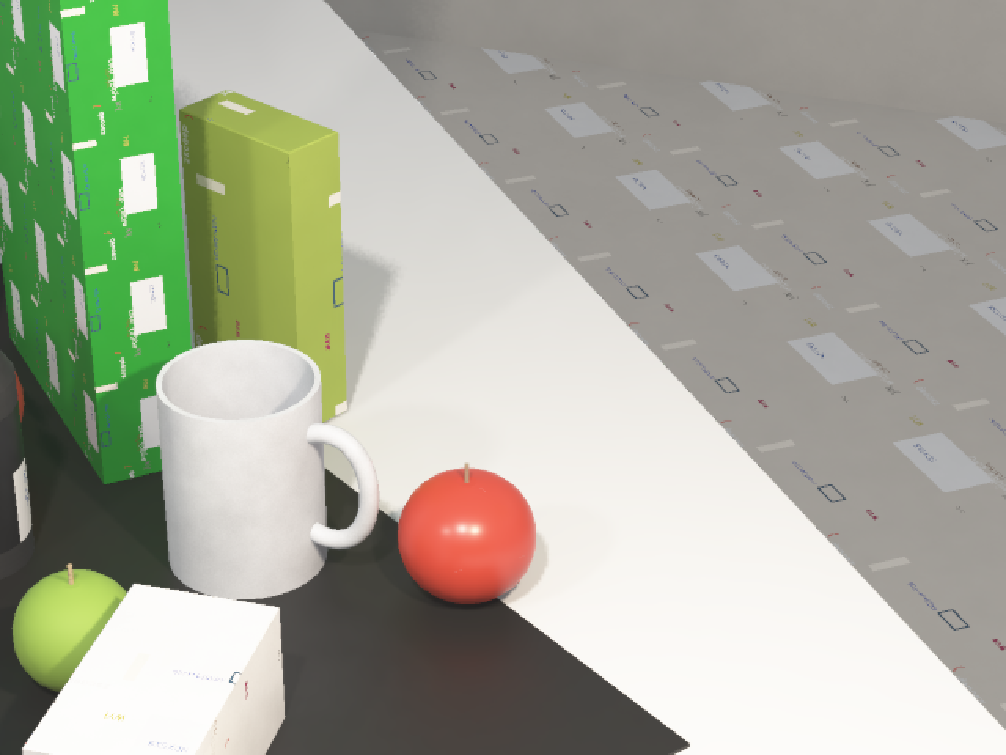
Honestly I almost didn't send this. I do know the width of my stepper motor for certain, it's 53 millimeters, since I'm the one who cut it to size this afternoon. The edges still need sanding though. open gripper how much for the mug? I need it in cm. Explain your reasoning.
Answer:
Depth ≈ 119.8 cm
Edge pixels: (164, 475), (369, 459)
Span in the image = √((369 − 164)² + (475 − 459)²) = 206 px
Focal length ≈ 2420 px
Actual span = depth × span in the image ÷ focal length = 119.8 × 206 ÷ 2420 = 10.2 cm
